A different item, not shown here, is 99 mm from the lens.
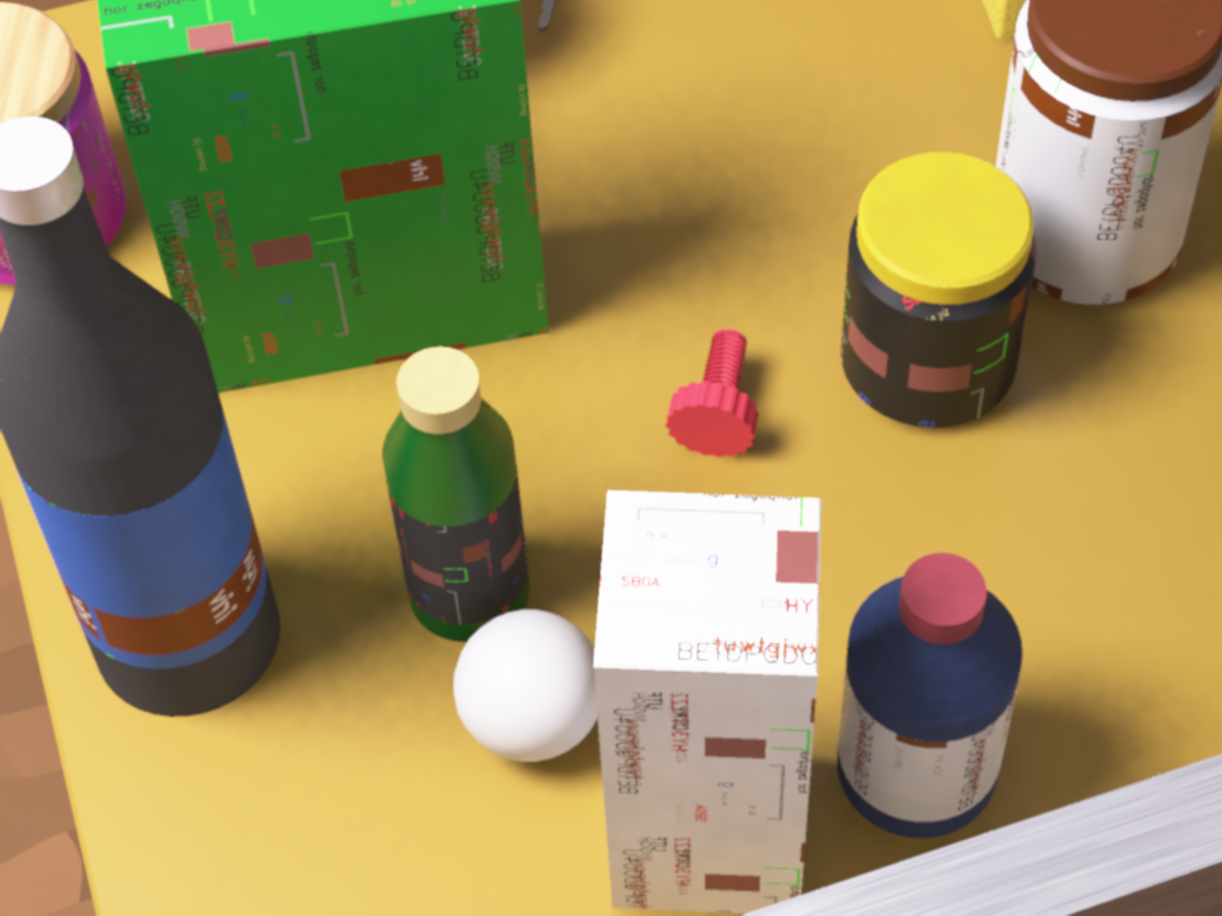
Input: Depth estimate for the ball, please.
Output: 943 mm.
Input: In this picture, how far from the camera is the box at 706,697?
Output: 808 mm.
